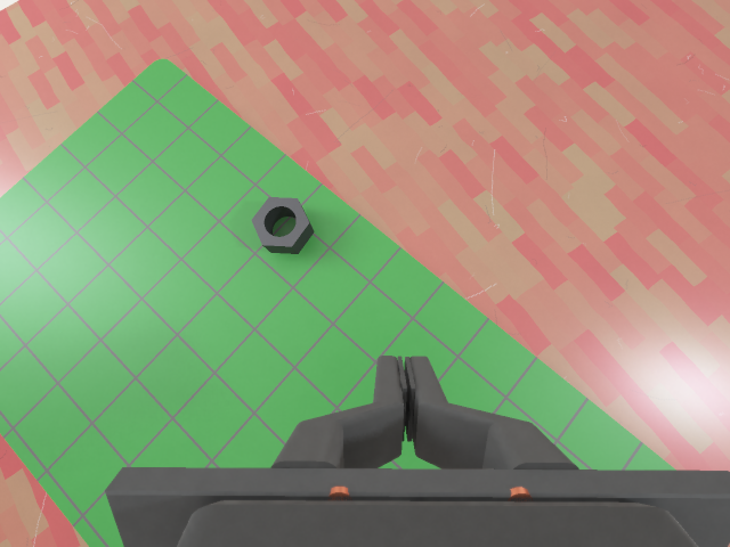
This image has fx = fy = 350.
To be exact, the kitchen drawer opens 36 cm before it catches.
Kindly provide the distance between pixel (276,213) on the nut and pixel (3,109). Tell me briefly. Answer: Around 24 cm, point to point.
